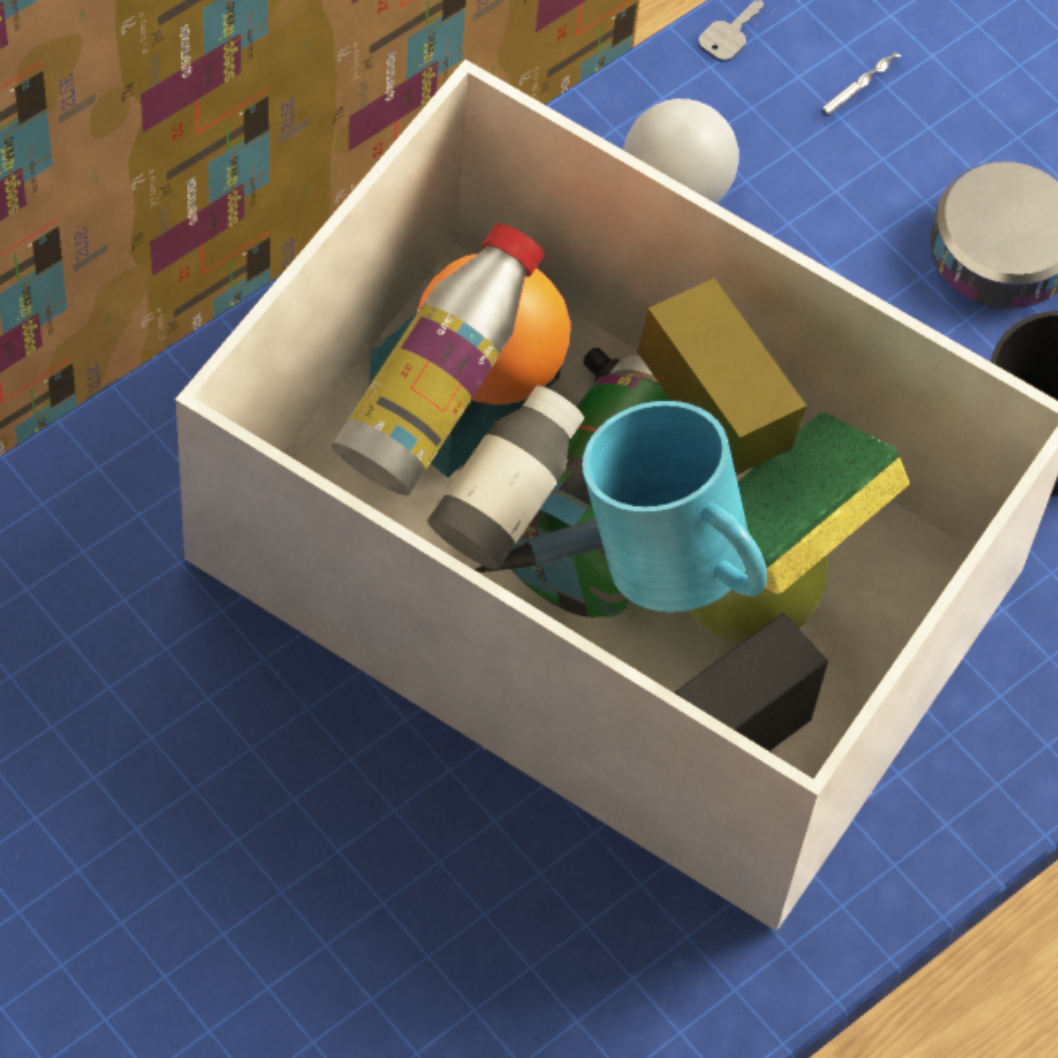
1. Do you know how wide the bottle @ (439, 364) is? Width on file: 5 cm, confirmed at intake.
You said it's 5 cm.
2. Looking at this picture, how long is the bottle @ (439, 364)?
It's 16 cm long.
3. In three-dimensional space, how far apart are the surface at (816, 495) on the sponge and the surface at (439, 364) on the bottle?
22 cm
